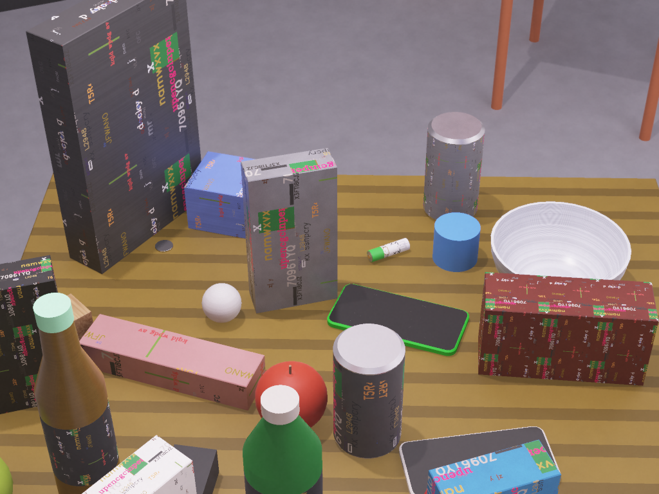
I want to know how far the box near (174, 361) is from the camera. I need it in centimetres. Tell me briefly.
114.7 cm, roughly.
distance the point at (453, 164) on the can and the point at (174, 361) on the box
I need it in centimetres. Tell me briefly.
I'd say 40.2 cm.
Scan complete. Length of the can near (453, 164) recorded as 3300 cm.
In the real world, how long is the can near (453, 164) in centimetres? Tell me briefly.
3300 cm can't be right. It looks like about 11.9 cm.
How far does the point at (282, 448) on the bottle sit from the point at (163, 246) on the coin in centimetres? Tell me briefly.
approx 50.3 cm
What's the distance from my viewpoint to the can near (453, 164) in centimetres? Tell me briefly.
That's 131.5 cm.
